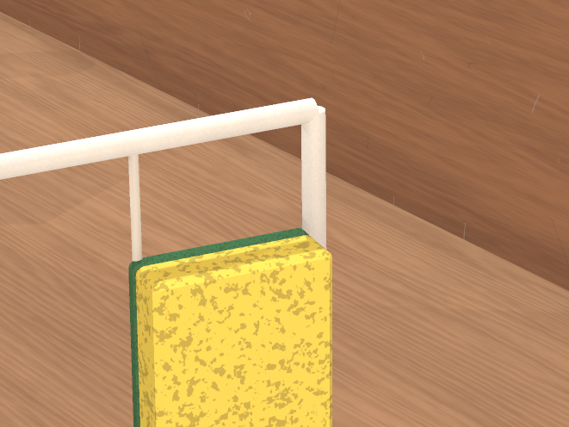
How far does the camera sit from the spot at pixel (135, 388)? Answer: 0.953 m from the camera.
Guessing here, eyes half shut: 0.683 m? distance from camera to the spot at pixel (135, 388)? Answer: Depth: 0.953 m.
